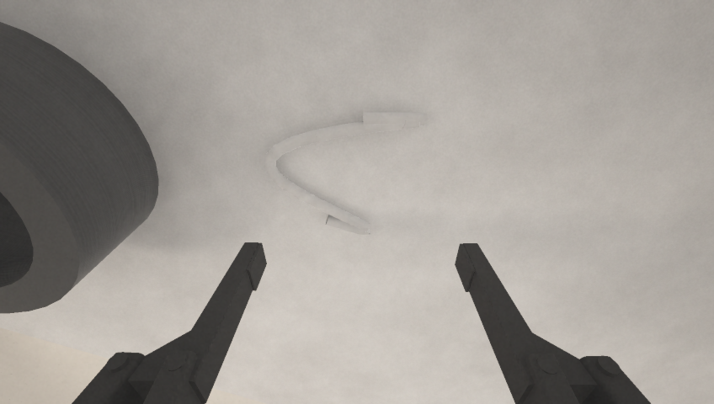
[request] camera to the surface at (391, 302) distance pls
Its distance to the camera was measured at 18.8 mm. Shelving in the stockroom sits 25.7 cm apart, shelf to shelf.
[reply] About 18.8 cm, going by the photo. Is 18.8 mm a typo?
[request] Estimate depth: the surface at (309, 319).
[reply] 19.7 cm from the camera.
